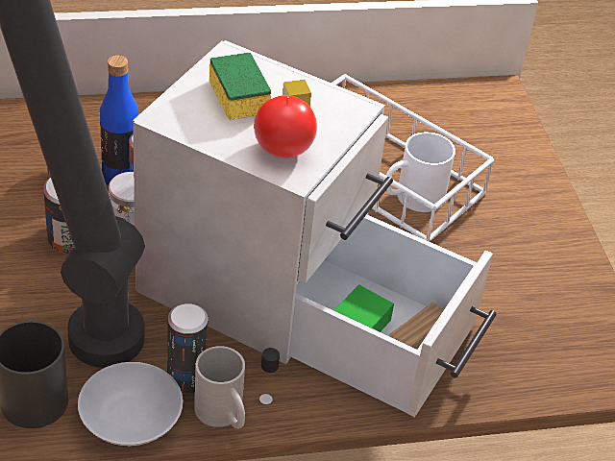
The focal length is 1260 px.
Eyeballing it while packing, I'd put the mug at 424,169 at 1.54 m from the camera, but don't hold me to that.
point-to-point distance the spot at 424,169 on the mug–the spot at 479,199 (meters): 0.14
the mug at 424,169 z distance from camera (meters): 2
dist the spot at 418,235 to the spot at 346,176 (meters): 0.38
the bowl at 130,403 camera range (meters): 1.72
